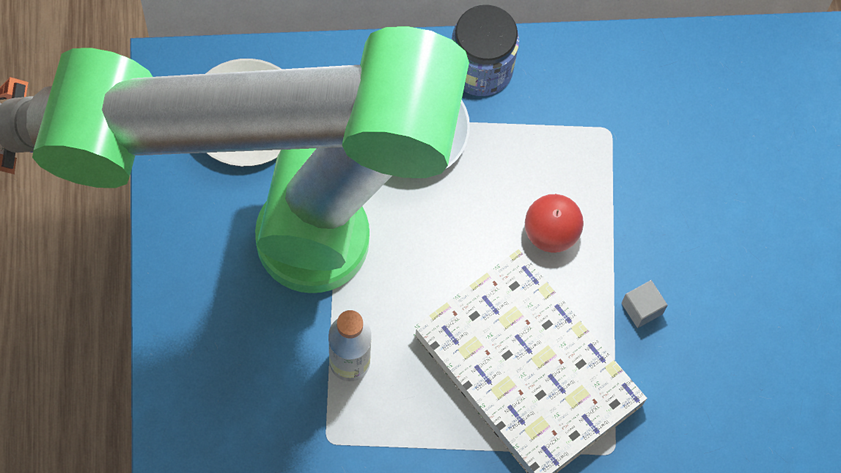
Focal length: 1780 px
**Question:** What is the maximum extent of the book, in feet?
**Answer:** Along its longest axis, the book measures 0.8 ft.

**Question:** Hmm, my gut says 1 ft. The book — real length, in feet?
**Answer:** The true length of the book, not its pixel size, is 0.8 ft.

